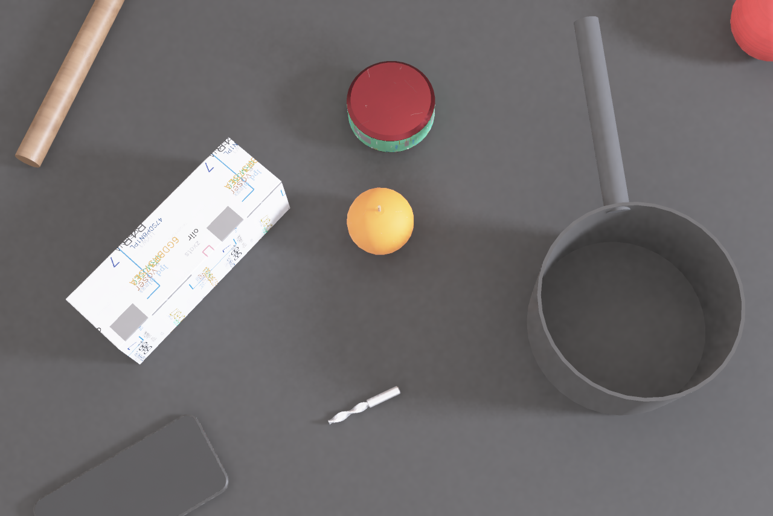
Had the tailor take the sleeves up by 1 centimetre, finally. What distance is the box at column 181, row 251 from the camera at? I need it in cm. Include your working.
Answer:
Physical size: about 20.1 cm
Opposite edges: (102, 332), (262, 165)
Apparent size = sqrt((262 - 102)^2 + (332 - 165)^2) = 231 px
Focal length: about 960 px
Distance from the camera = focal length * physical size / apparent size = 960 * 20.1 / 231 = 83.5 cm
